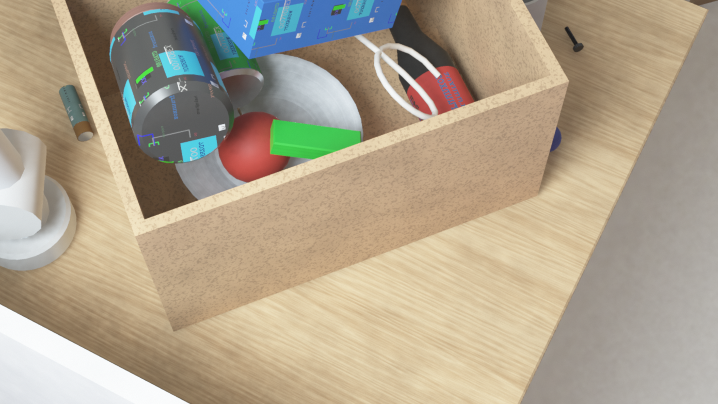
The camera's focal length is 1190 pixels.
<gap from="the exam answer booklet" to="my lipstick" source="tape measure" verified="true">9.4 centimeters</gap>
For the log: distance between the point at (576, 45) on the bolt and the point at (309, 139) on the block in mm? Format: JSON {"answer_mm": 375}
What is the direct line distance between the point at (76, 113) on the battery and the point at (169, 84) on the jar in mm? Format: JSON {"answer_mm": 318}
